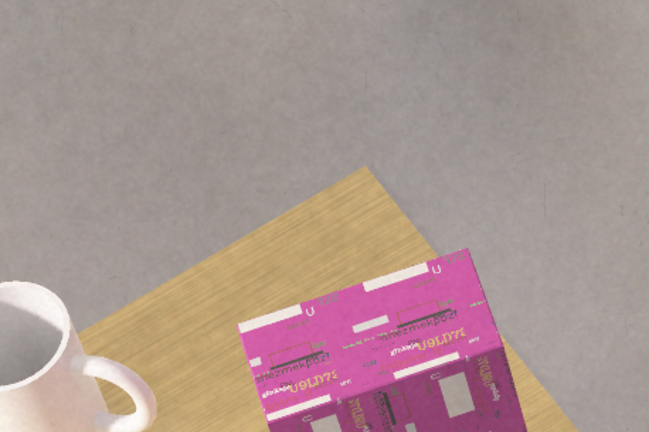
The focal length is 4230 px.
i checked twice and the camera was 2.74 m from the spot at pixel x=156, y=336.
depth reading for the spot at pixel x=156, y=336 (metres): 2.74
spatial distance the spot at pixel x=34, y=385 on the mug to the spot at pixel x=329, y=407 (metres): 0.26
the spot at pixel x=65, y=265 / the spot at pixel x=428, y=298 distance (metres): 0.42
